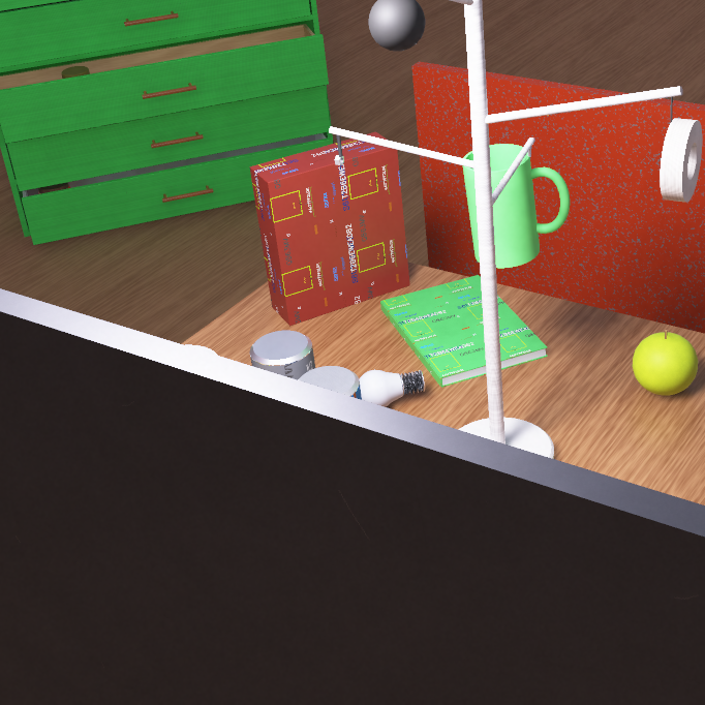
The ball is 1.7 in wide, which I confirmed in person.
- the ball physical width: 1.7 in.
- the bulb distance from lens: 57.6 in.
